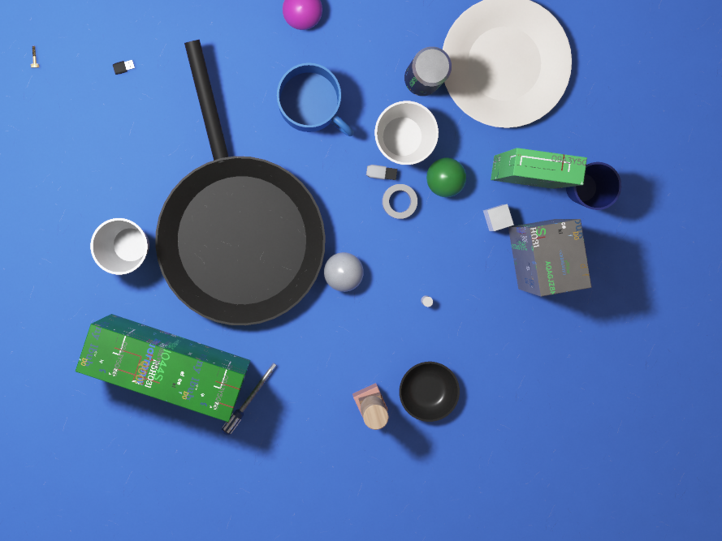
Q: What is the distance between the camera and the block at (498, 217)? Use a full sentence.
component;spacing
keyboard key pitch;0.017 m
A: The block at (498, 217) is at a depth of 1.67 m.
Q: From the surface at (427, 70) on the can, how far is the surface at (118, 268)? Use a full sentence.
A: As the crow flies, the surface at (427, 70) on the can to the surface at (118, 268) is 0.5 m.
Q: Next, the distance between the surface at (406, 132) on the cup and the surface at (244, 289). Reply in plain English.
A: Straight-line distance, the surface at (406, 132) on the cup to the surface at (244, 289): 0.33 m.
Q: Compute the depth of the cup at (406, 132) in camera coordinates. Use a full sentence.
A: Measured from the camera, the cup at (406, 132) is 1.7 m away.
